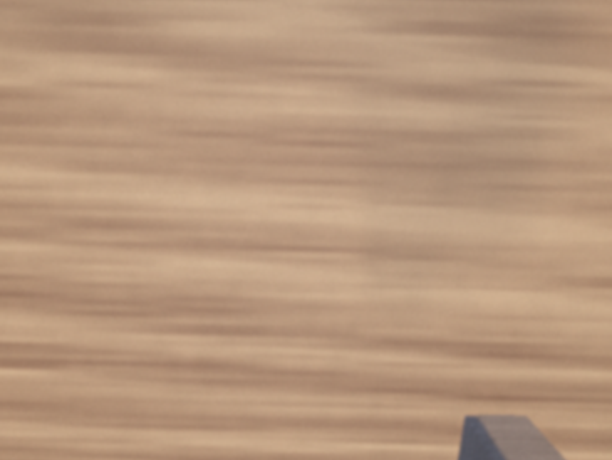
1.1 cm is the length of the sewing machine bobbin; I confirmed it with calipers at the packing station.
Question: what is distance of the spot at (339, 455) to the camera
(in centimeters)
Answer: 16.2 cm

